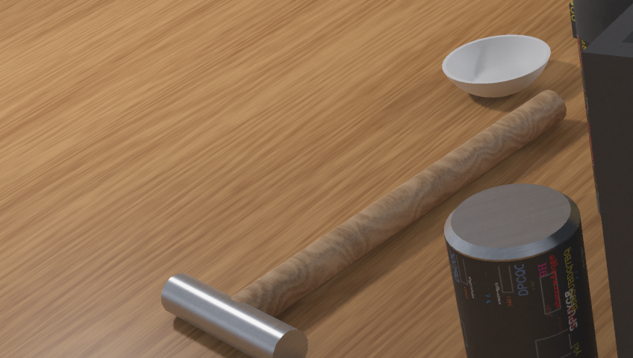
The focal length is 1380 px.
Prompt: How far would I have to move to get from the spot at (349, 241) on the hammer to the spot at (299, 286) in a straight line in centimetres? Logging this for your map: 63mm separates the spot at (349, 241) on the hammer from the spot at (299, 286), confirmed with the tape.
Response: 6.3

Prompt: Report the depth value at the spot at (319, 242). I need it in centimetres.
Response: 115.3

